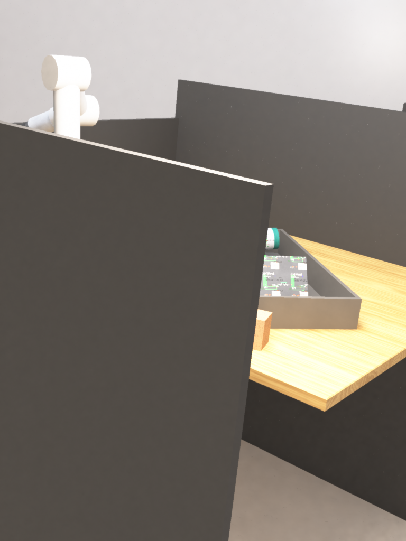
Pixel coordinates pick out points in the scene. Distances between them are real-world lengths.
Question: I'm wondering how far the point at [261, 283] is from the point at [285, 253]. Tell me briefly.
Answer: About 441 mm.

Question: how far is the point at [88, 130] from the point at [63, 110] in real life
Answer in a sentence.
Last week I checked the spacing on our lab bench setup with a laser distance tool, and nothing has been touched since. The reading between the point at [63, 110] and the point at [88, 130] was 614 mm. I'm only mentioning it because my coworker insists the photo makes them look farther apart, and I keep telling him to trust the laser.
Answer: You said it's 614 mm.

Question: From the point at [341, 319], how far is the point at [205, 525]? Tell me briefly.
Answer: Straight line: 670 mm.

